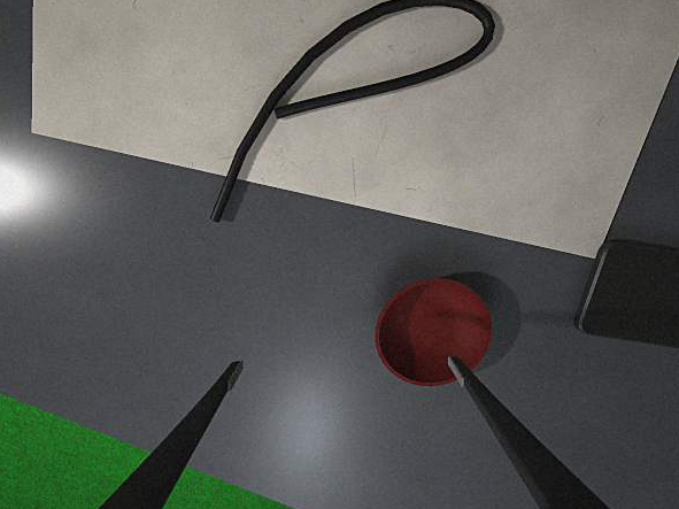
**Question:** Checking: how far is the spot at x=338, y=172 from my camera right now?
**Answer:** 226 mm

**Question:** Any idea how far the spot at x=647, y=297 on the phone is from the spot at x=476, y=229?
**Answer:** 140 mm

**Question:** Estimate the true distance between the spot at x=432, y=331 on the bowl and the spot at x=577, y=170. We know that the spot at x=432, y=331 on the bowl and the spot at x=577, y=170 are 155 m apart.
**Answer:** That 155 m doesn't fit this picture. I'd estimate 155 mm.

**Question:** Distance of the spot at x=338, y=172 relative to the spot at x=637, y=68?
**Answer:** 210 mm

